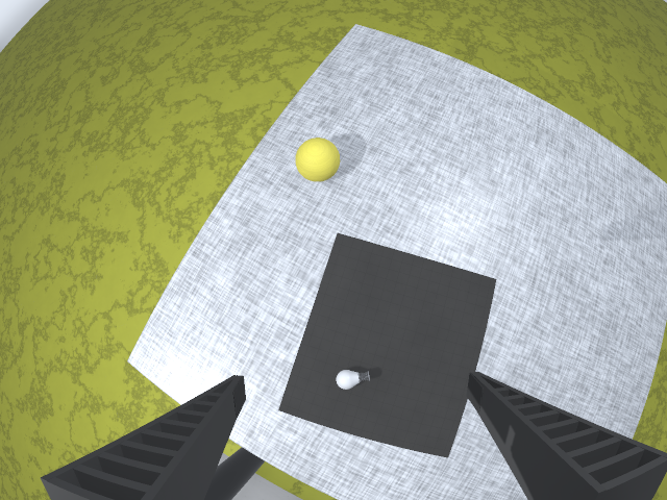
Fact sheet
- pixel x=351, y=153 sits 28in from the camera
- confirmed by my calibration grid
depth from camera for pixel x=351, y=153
28in

